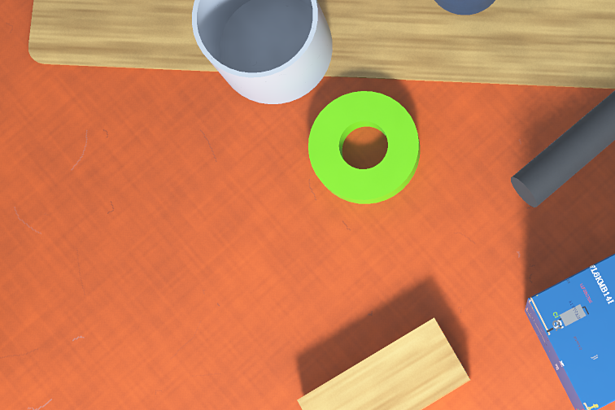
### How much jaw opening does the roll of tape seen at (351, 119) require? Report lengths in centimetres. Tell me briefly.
Approximately 7.1 centimeters.

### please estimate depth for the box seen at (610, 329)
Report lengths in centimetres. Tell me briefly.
About 81 centimeters from the camera.

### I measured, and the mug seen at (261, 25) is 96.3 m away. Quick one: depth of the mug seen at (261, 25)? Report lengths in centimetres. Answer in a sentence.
That 96.3 m doesn't fit this picture. I'd estimate 96.3 centimeters.

